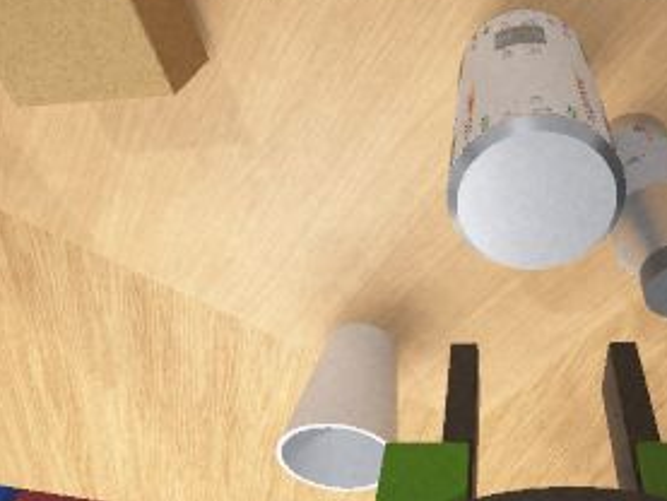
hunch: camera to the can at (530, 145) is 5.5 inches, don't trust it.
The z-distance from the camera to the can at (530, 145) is 7.4 inches.
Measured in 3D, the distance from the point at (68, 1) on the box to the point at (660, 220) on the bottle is 10.2 inches.
